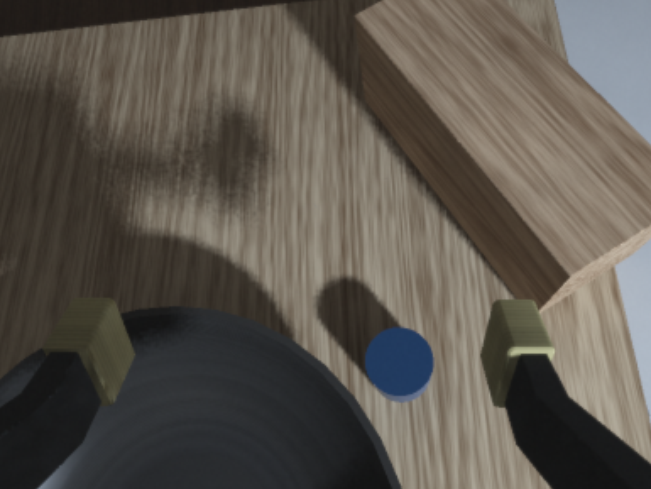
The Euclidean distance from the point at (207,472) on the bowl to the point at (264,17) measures 0.247 m.
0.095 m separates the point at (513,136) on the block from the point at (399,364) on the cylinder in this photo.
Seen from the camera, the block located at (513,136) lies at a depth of 0.185 m.
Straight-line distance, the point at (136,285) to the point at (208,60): 0.137 m.
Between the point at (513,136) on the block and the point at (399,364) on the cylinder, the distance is 0.095 m.
